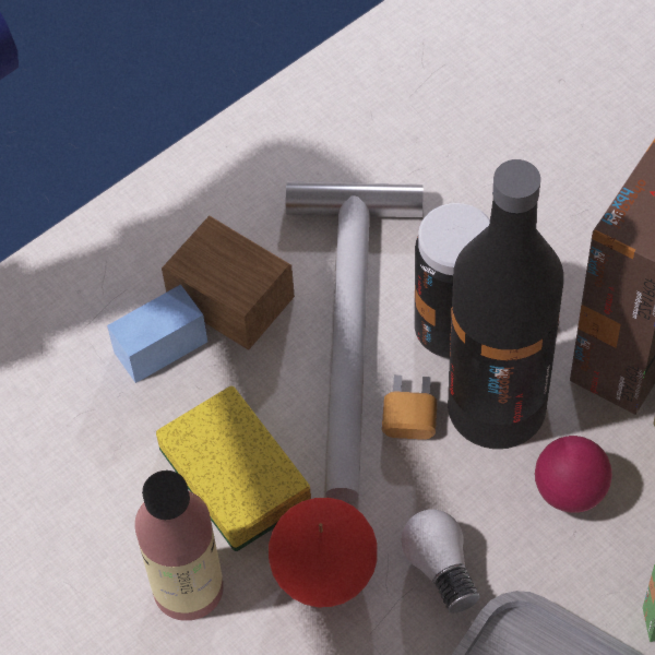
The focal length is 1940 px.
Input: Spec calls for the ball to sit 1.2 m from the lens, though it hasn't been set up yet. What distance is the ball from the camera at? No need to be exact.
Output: 1.4 m from the camera.
